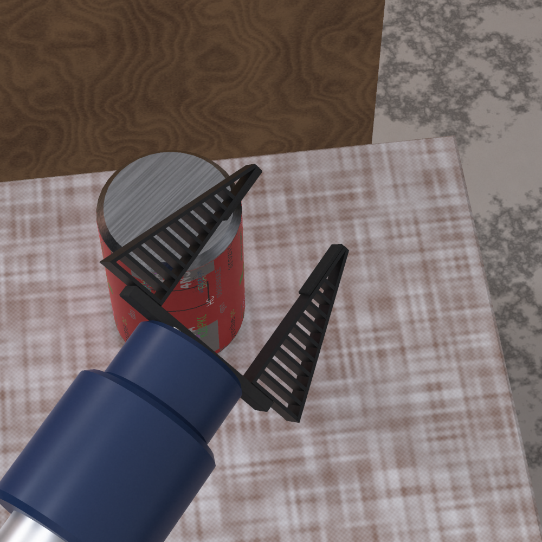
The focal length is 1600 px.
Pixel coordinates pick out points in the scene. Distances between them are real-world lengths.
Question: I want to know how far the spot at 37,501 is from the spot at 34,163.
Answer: About 76.2 cm.

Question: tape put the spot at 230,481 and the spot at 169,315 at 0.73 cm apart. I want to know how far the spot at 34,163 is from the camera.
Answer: About 139 cm.

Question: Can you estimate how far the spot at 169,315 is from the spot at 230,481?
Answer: I think there's been a mix-up: it looks like 17.5 cm, not 0.73 cm.

